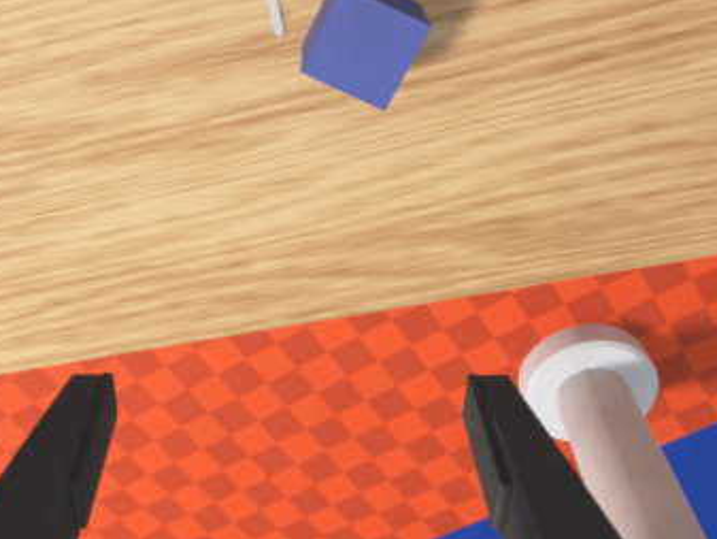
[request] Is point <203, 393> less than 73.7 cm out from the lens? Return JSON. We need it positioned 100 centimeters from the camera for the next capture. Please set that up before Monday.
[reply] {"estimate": true}
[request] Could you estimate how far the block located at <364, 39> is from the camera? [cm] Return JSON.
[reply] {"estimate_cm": 39.7}
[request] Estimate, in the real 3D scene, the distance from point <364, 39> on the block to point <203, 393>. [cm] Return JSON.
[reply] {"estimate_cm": 29.8}
